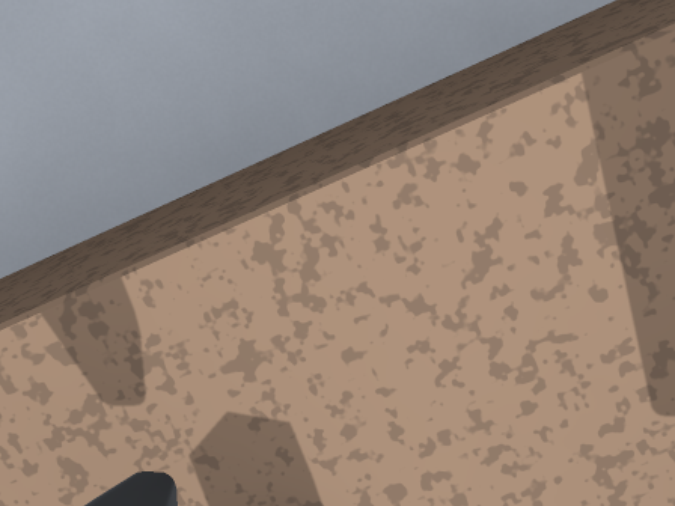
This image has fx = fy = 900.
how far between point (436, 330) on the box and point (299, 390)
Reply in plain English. Just about 0.9 inches.
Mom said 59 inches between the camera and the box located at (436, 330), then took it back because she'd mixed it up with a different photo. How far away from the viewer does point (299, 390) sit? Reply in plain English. Its depth is about 5.2 inches.
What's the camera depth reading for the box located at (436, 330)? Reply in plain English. Roughly 5.1 inches.
